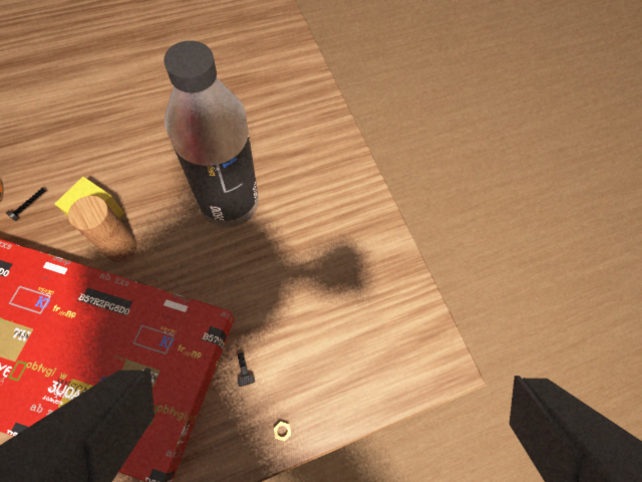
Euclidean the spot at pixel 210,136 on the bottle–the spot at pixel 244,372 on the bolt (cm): 19.3
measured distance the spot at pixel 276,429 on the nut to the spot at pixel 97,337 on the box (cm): 16
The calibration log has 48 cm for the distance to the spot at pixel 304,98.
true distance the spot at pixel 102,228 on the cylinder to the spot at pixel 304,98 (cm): 24.9
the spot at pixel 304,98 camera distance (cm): 48
